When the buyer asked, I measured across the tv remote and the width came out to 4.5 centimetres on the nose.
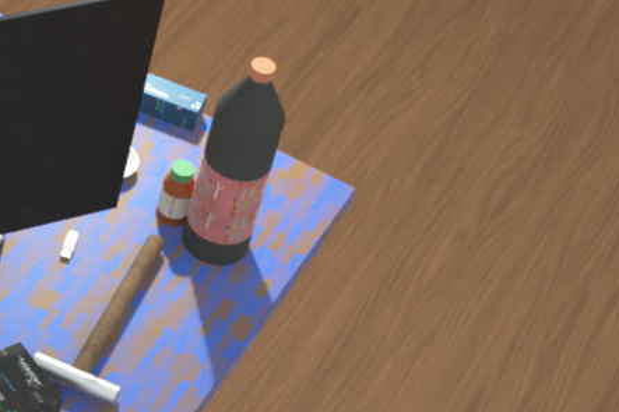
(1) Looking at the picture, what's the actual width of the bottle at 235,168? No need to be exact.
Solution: approximately 9 centimetres
